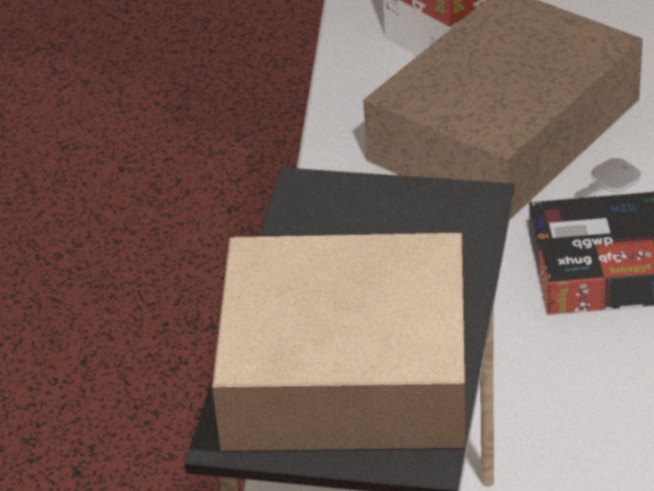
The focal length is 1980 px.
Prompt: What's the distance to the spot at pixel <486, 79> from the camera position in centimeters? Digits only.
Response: 127

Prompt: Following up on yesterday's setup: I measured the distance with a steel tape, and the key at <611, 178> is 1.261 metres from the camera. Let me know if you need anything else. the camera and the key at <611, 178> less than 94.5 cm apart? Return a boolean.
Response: false

